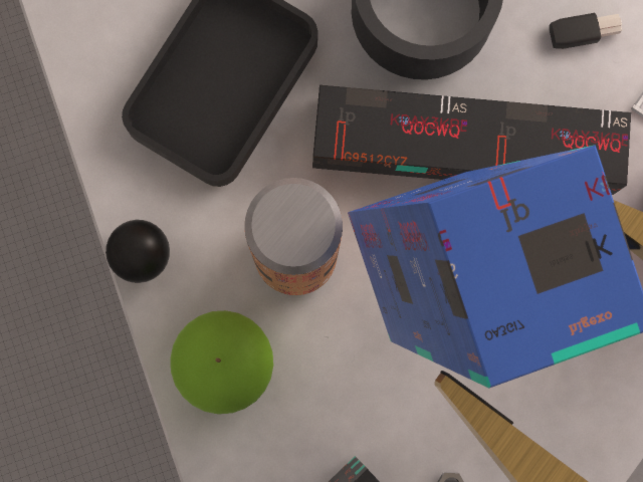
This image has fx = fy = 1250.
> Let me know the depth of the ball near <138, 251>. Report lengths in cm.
76.4 cm
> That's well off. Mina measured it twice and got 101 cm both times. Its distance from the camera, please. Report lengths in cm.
101 cm
